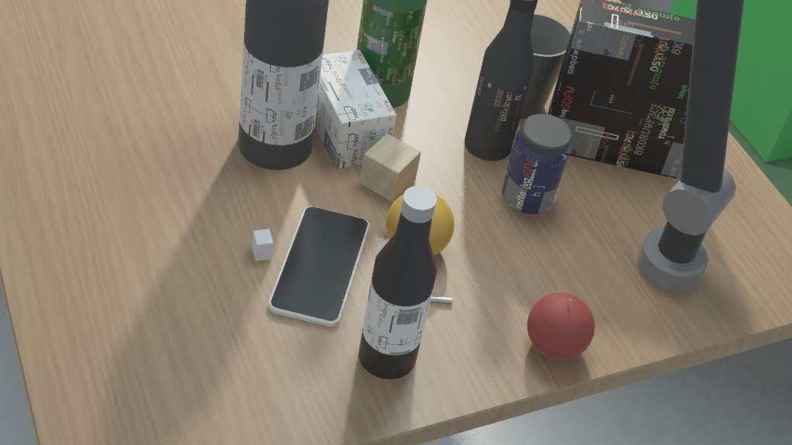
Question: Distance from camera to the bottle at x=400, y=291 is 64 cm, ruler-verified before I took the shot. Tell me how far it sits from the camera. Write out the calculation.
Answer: Distance = 64.0 cm (given)
So the depth is 64.0 cm.
